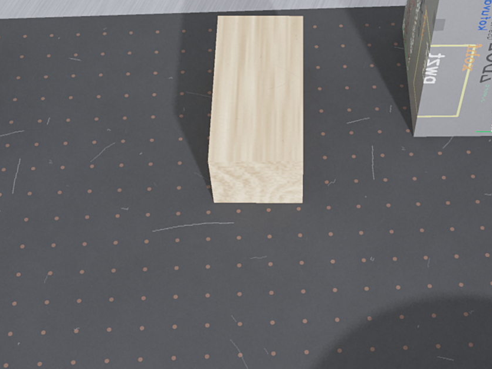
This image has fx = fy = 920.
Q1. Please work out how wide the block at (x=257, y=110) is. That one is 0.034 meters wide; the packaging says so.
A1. 0.034 meters

